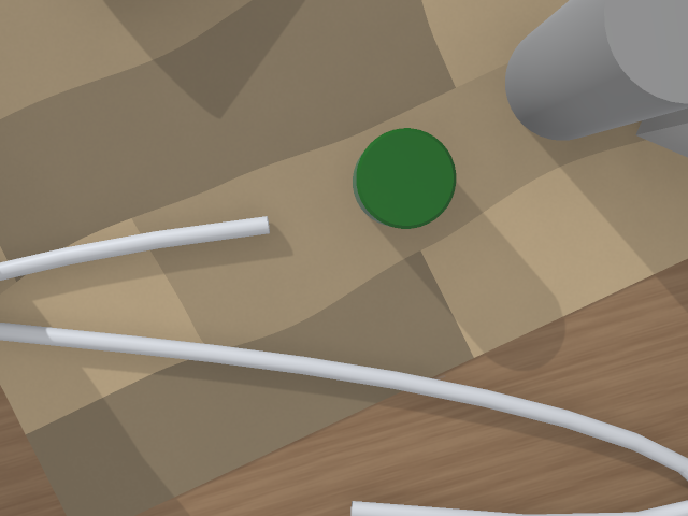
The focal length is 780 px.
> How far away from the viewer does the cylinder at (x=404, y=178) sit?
The camera sees the cylinder at (x=404, y=178) at a depth of 15.8 centimetres.
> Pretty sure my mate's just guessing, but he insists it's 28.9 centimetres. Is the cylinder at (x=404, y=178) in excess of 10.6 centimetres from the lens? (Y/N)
Y
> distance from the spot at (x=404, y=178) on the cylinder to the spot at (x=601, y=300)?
From the spot at (x=404, y=178) on the cylinder to the spot at (x=601, y=300) it is 5.9 centimetres.
